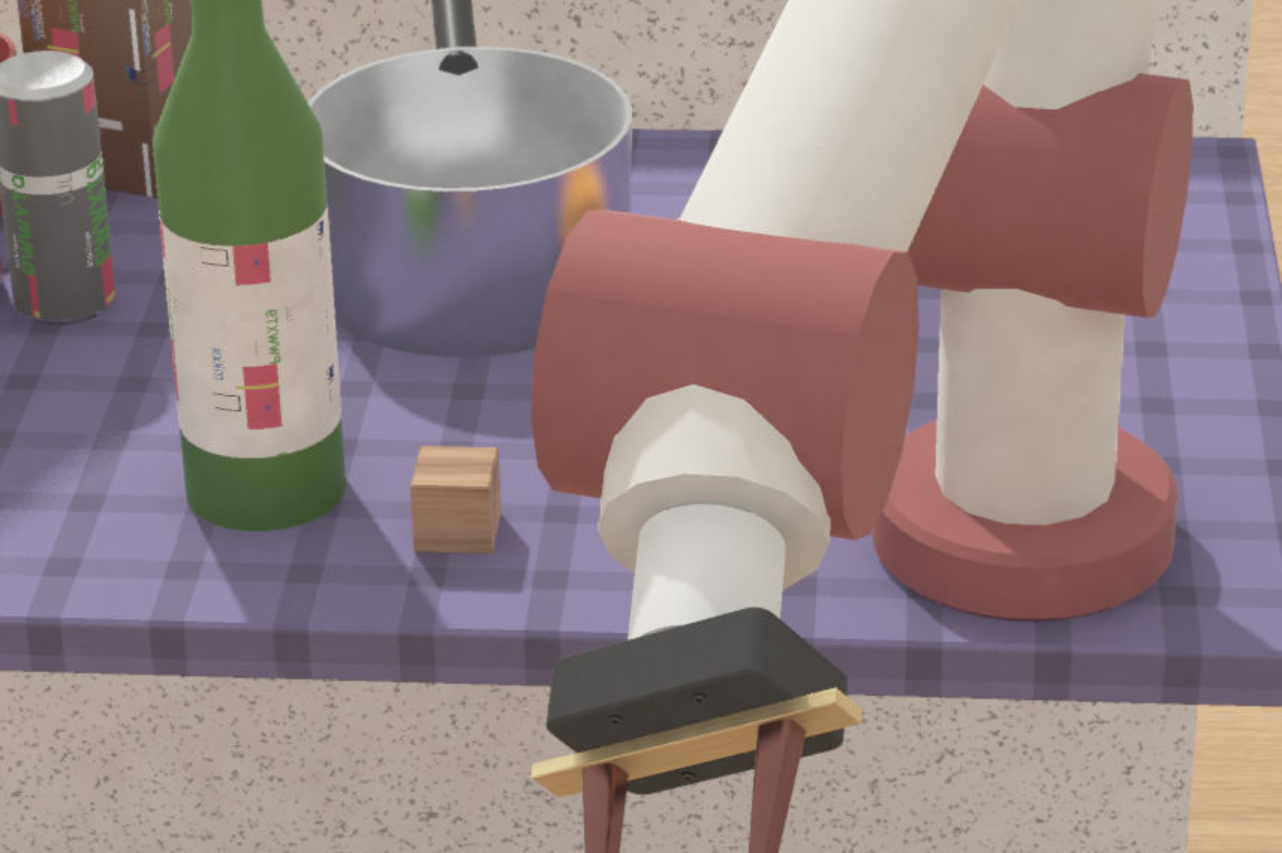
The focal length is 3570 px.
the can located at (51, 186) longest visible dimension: 0.14 meters
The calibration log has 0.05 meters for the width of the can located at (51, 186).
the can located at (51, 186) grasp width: 0.05 meters
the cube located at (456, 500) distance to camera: 1.54 meters
